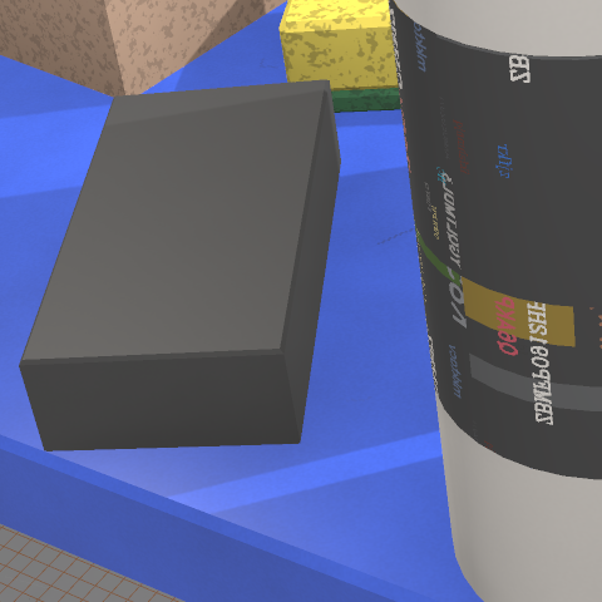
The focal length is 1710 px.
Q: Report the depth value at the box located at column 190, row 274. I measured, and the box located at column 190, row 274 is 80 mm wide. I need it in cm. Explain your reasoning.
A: Actual size = 8.0 cm, as given
Endpoints: (60, 247), (322, 285)
Size in the image = sqrt((322 - 60)^2 + (285 - 247)^2) = 265 px
Depth = focal length * actual size / size in the image = 1710 * 8.0 / 265 = 51.6 cm
